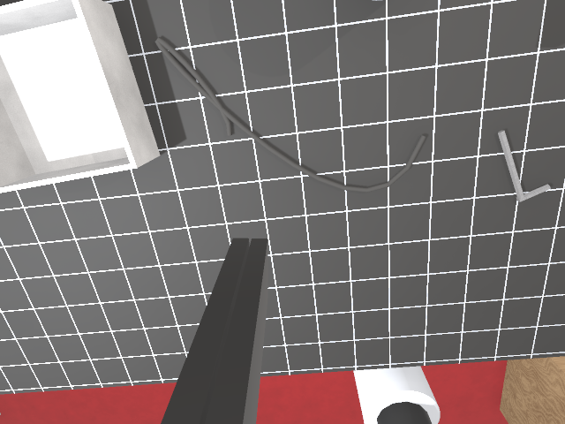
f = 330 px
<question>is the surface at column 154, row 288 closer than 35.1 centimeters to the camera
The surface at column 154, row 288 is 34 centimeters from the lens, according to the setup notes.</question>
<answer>yes</answer>
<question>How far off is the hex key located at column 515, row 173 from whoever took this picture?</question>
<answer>28 centimeters.</answer>
